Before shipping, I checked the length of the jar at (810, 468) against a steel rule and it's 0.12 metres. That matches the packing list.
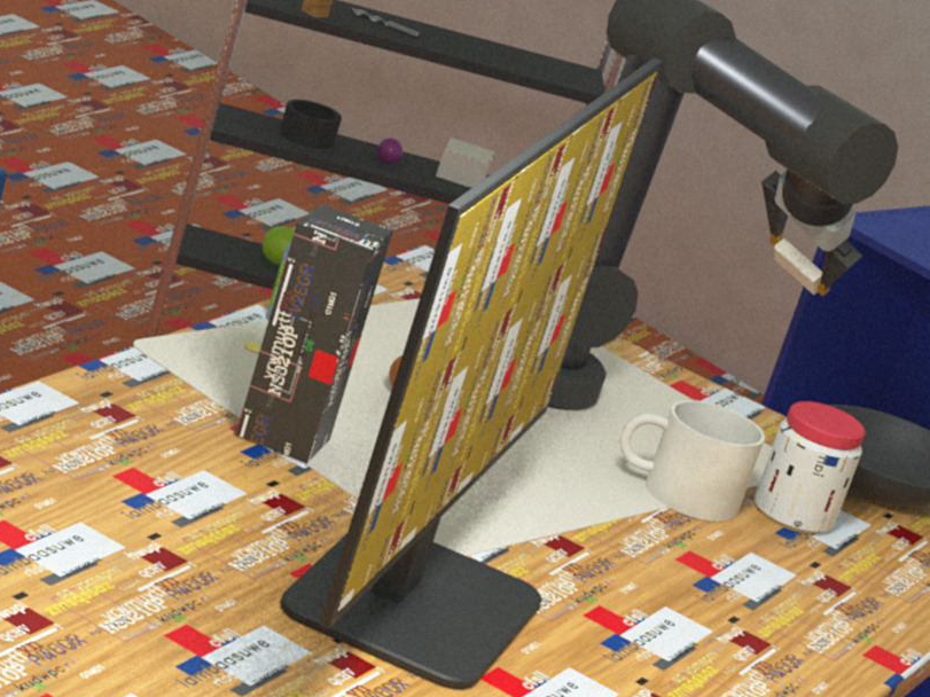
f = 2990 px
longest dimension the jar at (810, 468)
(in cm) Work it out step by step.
Actual span ≈ 12.0 cm, as given
So the length is 12.0 cm.
